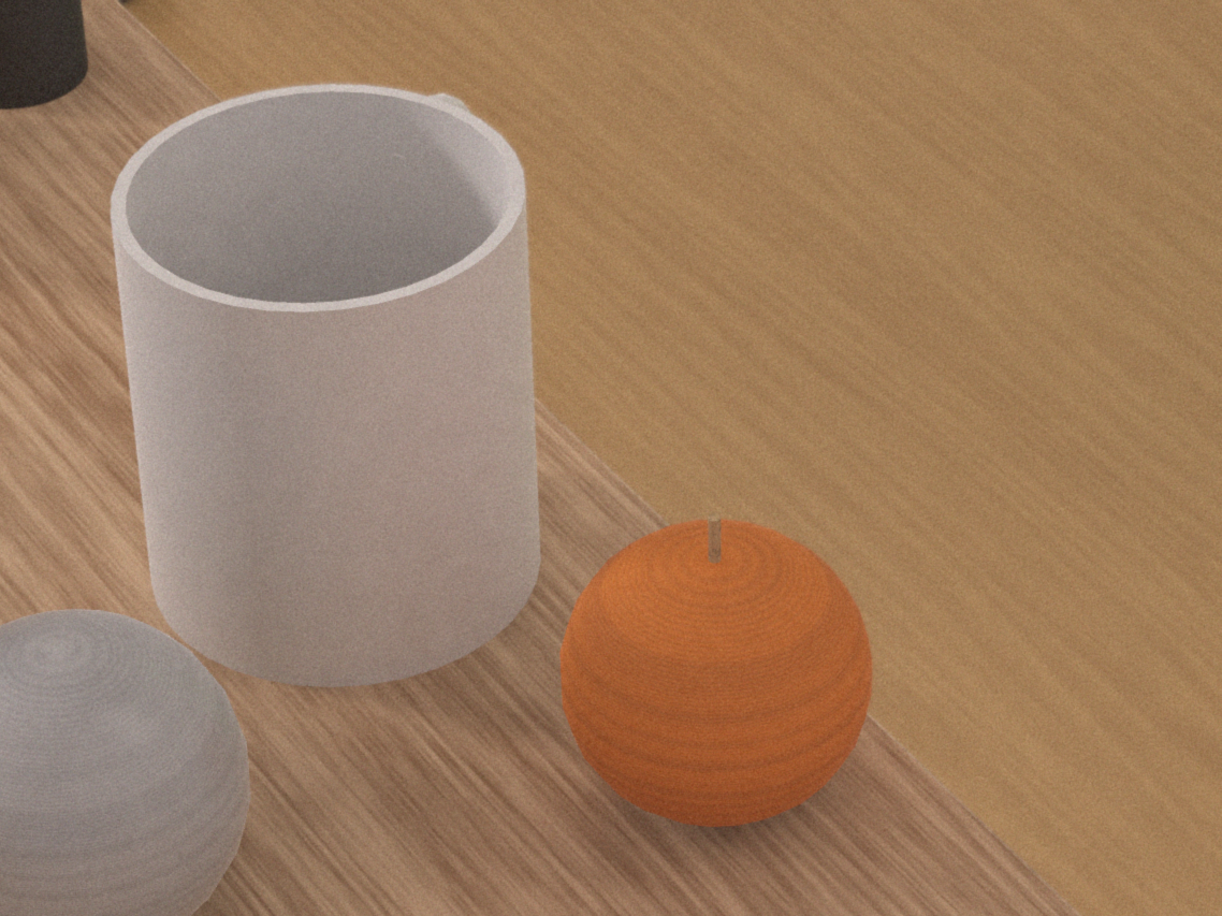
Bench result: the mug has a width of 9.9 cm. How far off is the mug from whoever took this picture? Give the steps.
Actual size = 9.9 cm (as stated)
Opposite edges: (131, 397), (532, 373)
Apparent size = √((532 - 131)² + (397 - 373)²) = 402 px
Focal length ≈ 4220 px
Depth = focal length · actual size / apparent size = 4220 · 9.9 / 402 = 103.9 cm
